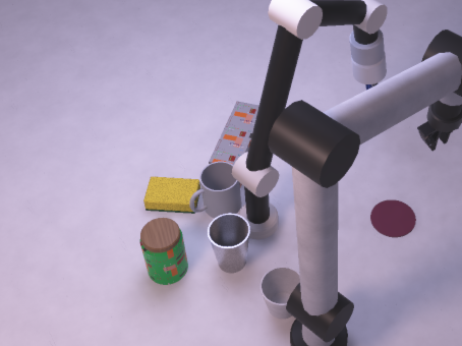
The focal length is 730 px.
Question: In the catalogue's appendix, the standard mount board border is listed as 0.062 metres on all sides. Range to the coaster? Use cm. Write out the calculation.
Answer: True size: about 10.0 cm
Edges: (370, 218), (415, 218)
Size in pixels = 415 - 370 = 45 px
Depth = focal length * true size / size in pixels = 730 * 10.0 / 45 = 162.2 cm
